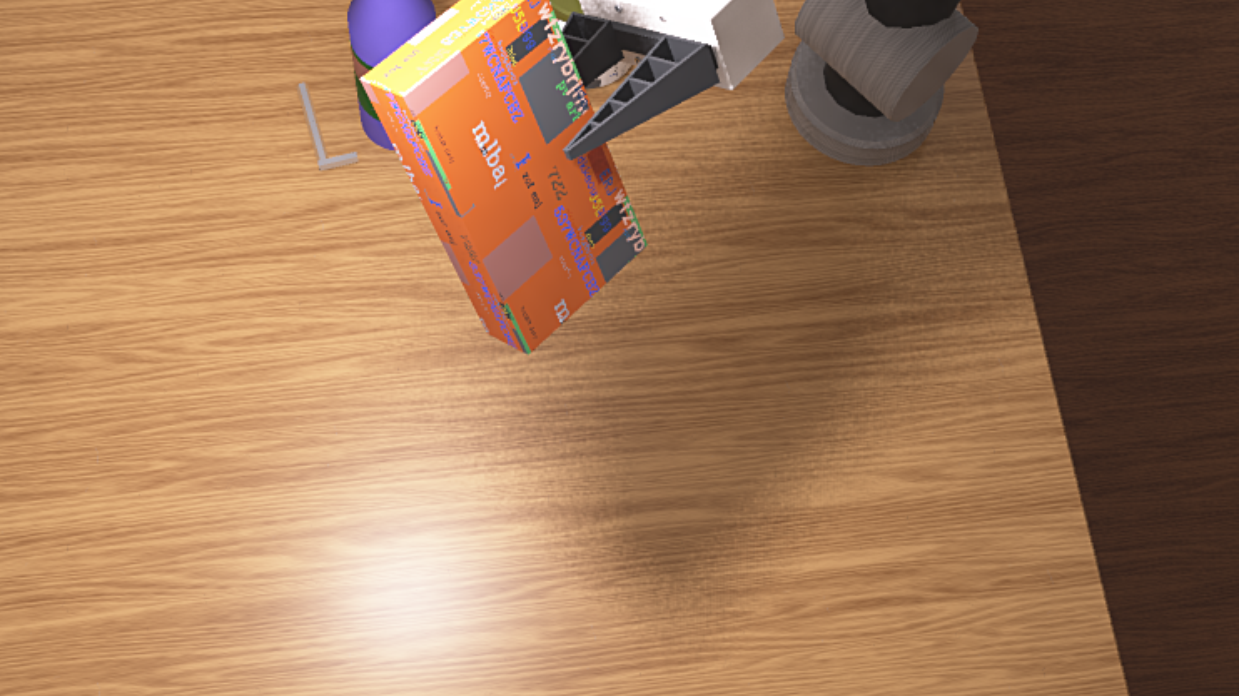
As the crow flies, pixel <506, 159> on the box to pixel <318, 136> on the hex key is 17.7 inches.
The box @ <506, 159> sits 36.1 inches from the camera.
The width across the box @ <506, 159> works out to 3.7 inches.
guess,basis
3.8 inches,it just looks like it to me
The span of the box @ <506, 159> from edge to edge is 3.7 inches.
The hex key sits 52.2 inches from the camera.
